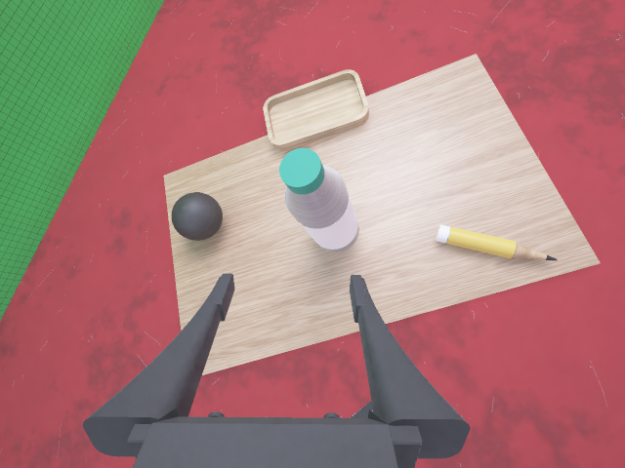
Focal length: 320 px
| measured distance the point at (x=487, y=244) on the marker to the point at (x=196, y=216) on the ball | 296 millimeters |
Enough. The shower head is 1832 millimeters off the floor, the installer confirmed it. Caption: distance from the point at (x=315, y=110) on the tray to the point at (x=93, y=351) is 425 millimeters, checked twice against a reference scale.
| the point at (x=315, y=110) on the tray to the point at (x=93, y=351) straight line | 425 millimeters |
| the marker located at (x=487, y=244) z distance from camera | 316 millimeters |
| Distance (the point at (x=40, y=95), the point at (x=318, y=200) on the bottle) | 563 millimeters |
